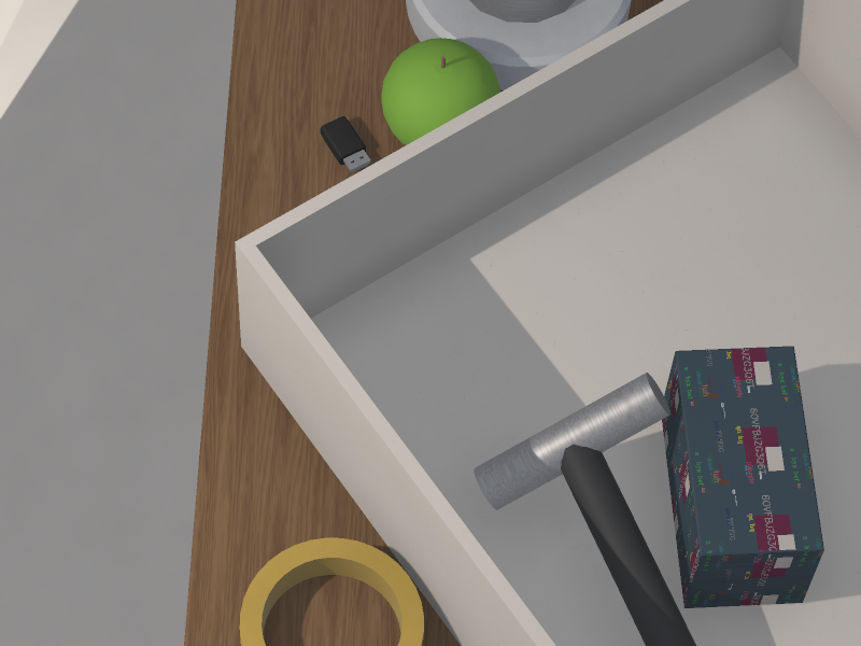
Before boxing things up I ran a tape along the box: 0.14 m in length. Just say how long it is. 0.14 m
